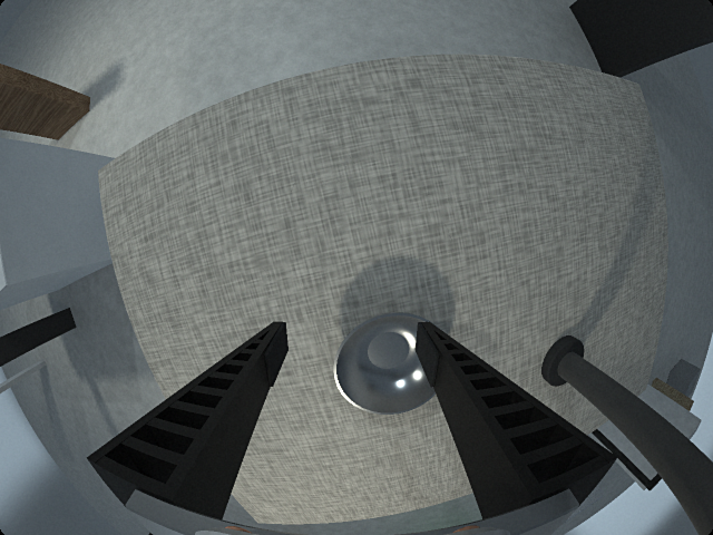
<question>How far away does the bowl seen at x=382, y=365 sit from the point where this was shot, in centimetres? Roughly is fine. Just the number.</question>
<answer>35</answer>
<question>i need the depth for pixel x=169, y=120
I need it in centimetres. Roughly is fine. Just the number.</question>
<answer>86</answer>
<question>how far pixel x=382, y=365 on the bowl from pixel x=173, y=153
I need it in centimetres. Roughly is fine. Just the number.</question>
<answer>40</answer>
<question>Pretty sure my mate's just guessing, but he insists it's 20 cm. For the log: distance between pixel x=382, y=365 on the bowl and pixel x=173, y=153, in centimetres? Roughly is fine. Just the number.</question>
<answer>40</answer>
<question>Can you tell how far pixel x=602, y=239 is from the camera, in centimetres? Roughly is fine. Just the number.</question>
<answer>33</answer>
